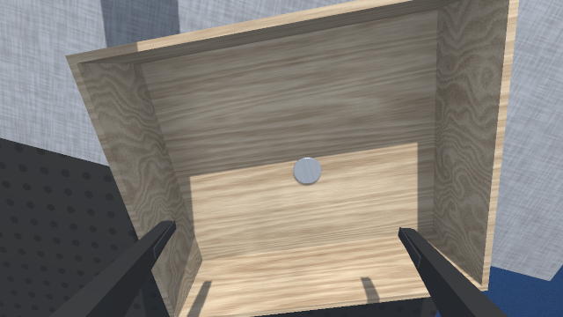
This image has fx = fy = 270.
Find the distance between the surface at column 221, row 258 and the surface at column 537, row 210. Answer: 275 mm
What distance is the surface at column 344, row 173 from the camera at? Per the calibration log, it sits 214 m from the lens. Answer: It looks closer to 214 mm, so I'd double-check that 214 m.
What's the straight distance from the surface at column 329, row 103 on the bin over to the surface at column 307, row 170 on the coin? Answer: Close to 54 mm.
